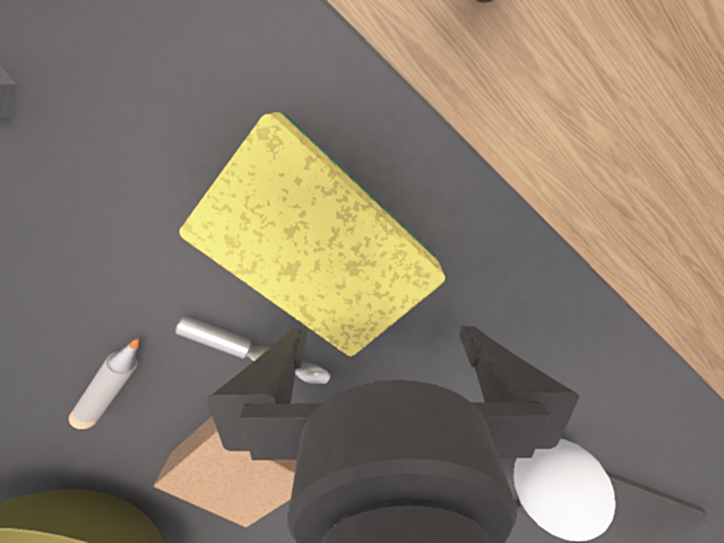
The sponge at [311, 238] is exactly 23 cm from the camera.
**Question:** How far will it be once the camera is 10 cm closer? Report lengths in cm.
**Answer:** 13

